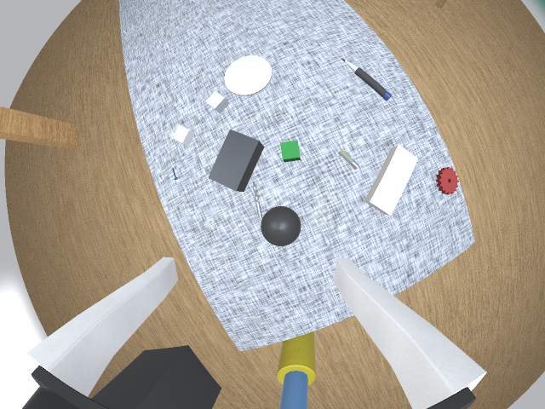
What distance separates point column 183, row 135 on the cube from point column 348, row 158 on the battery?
My estimate is 31.1 centimetres.
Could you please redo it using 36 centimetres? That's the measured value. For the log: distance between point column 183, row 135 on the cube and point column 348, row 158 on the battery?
It's 36 centimetres.
